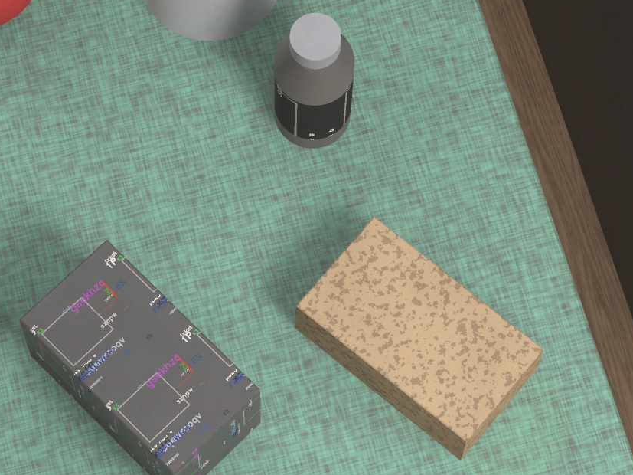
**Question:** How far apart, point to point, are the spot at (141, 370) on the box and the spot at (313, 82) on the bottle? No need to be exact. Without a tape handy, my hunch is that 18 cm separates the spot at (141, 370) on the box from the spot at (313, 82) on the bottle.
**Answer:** 20 cm.

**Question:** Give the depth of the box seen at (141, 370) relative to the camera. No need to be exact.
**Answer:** 142 cm.

